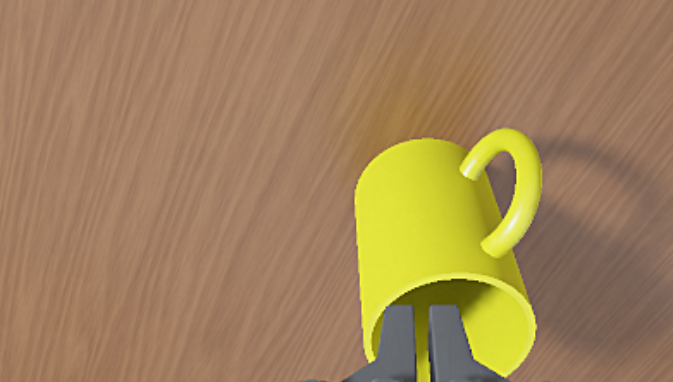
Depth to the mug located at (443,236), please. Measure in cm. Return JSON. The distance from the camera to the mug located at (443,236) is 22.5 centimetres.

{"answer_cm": 22.5}

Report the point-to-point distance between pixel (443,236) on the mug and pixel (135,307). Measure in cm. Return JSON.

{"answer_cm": 15.9}

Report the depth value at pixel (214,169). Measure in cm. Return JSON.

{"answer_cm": 28.3}

